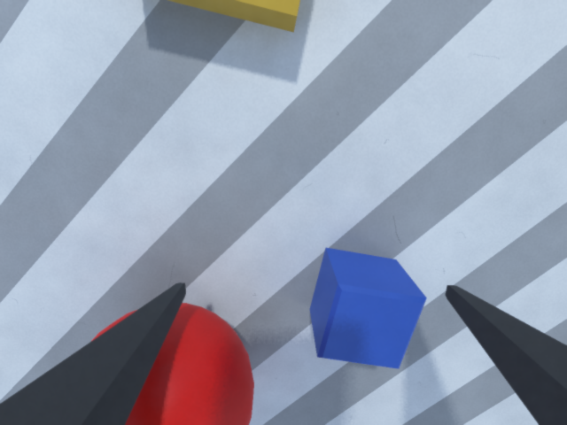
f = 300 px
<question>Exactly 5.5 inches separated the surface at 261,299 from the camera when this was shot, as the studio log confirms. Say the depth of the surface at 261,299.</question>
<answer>Relative to the camera, the surface at 261,299 sits at a depth of 5.5 inches.</answer>
